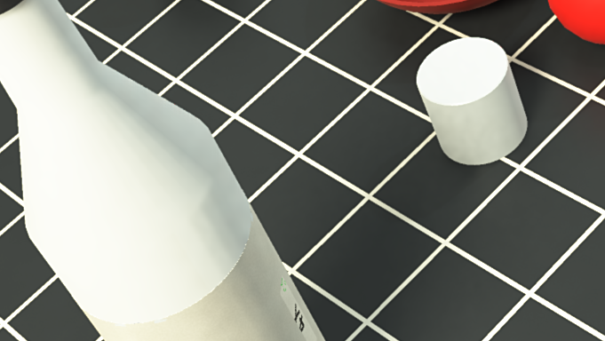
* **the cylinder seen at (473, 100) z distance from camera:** 722 millimetres
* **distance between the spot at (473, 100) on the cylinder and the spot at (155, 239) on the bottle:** 245 millimetres
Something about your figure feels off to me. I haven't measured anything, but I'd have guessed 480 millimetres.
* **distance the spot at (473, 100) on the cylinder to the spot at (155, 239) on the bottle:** 245 millimetres
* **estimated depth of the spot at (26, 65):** 490 millimetres
